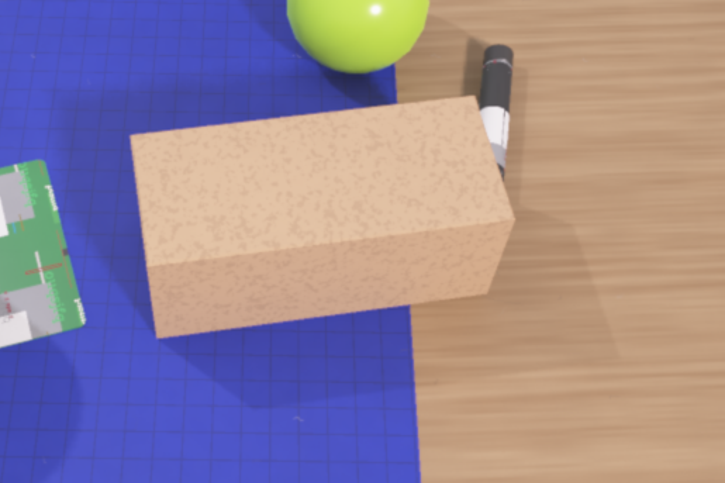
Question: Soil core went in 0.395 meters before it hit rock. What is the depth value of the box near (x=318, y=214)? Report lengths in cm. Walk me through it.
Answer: True size ≈ 8.0 cm
Edges: (314, 114), (339, 312)
Apparent size = √((339 - 314)² + (312 - 114)²) = 200 px
Focal length ≈ 1120 px
Distance from the camera = focal length × true size / apparent size = 1120 × 8.0 / 200 = 44.8 cm
